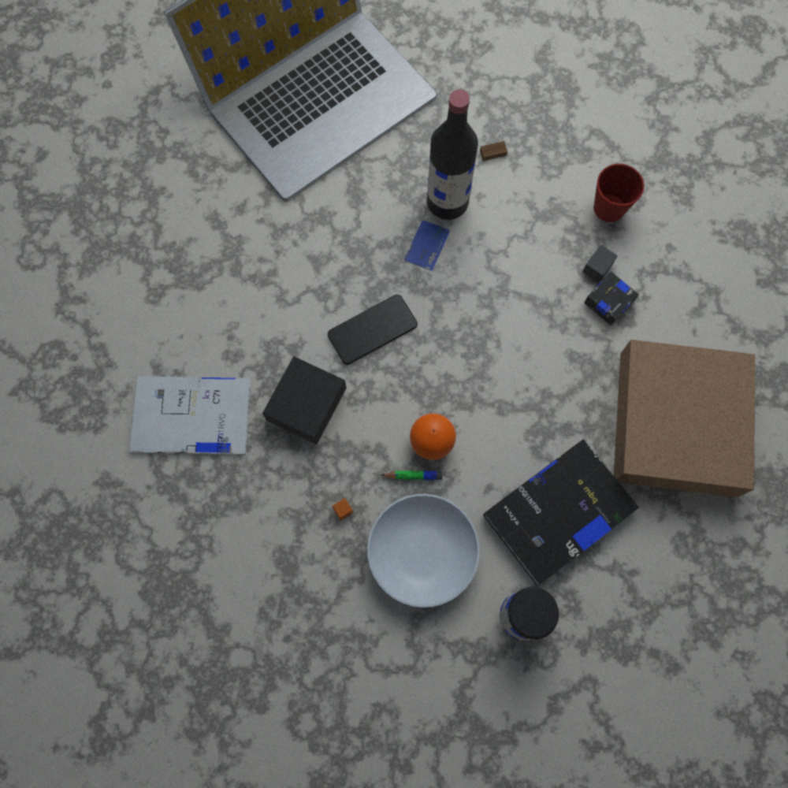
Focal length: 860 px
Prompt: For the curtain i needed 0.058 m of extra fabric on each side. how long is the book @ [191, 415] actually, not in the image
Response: approx. 0.19 m

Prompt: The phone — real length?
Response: approx. 0.15 m

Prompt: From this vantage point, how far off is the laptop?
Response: approx. 1.61 m

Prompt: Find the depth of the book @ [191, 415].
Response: approx. 1.43 m

